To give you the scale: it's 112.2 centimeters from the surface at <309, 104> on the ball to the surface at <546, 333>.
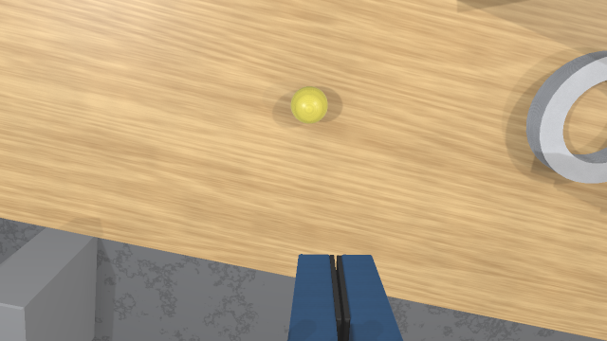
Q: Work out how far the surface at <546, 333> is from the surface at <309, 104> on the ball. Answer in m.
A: 1.122 m
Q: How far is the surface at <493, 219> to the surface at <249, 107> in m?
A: about 0.222 m
